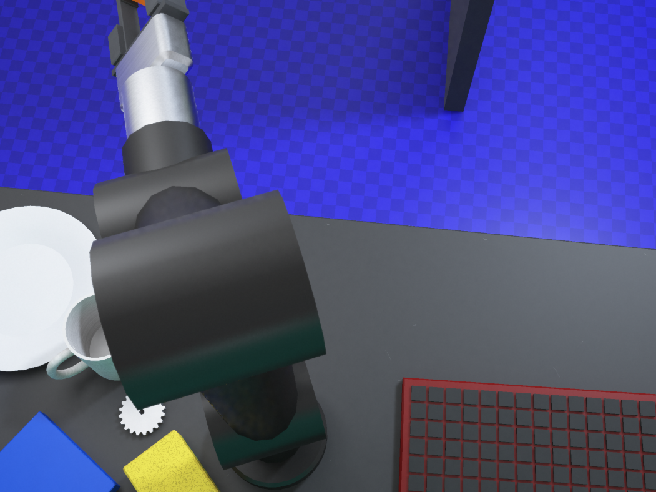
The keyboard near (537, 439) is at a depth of 885 mm.
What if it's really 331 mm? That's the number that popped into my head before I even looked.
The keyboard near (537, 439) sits 885 mm from the camera.
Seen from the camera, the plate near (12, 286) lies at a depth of 966 mm.
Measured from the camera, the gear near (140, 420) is 905 mm away.
